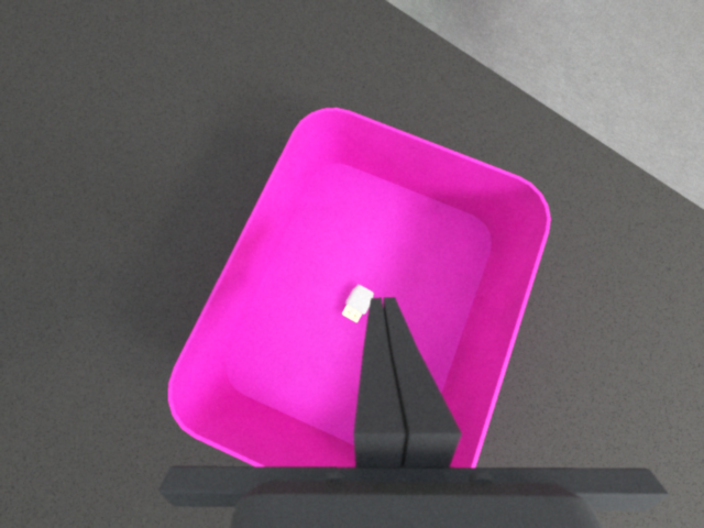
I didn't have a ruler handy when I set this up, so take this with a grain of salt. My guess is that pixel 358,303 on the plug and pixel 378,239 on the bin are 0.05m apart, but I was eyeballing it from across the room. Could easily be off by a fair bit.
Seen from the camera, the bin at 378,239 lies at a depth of 0.244m.
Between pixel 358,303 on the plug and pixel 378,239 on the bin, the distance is 0.062m.
